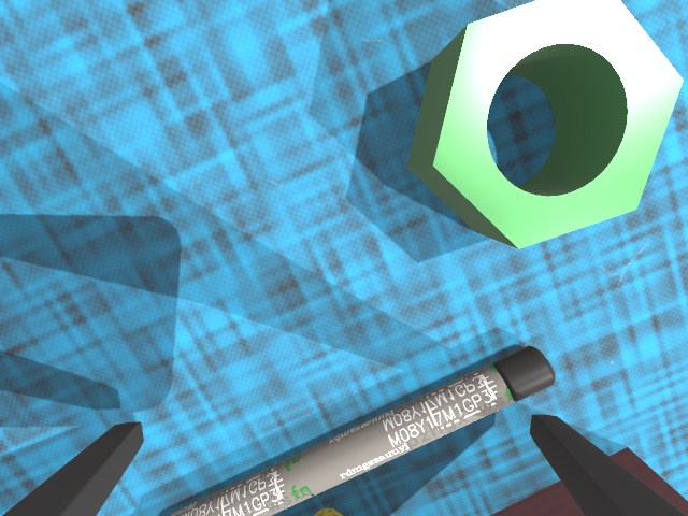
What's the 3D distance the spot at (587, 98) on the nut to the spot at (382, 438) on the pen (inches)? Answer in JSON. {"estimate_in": 3.3}
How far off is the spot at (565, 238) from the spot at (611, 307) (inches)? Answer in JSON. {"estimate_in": 0.9}
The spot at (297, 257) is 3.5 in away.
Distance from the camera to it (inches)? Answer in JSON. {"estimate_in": 3.5}
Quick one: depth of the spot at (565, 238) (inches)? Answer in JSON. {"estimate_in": 3.6}
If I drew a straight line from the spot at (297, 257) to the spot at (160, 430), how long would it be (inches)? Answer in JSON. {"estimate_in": 2.3}
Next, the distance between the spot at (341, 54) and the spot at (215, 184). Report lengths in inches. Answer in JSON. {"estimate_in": 1.5}
